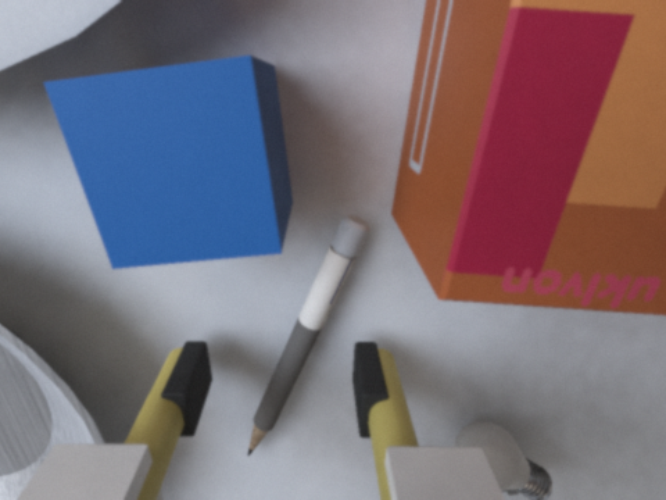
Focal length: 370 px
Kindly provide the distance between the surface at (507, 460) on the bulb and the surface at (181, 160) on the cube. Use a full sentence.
The distance from the surface at (507, 460) on the bulb to the surface at (181, 160) on the cube is 131 millimetres.
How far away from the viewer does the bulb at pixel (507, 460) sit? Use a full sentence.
The bulb at pixel (507, 460) is at a depth of 122 millimetres.
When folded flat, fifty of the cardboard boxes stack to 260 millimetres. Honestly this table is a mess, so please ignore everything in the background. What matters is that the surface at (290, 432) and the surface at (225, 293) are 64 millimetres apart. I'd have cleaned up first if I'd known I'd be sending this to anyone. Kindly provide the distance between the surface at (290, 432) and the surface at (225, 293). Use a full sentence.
In the real scene, the surface at (290, 432) and the surface at (225, 293) are separated by 64 millimetres, point to point.
